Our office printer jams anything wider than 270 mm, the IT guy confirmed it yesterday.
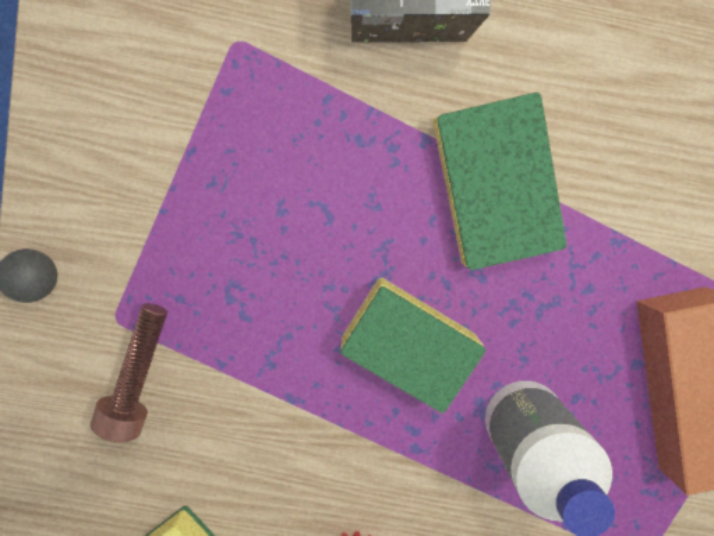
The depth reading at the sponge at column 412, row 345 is 411 mm.
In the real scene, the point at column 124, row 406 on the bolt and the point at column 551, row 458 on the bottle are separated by 304 mm, point to point.
